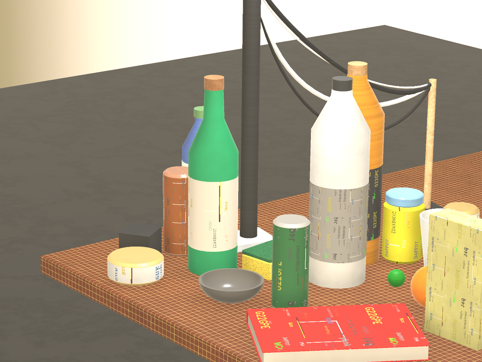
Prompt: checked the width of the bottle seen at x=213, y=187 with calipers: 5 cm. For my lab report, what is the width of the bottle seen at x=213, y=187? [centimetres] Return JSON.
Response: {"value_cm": 5}

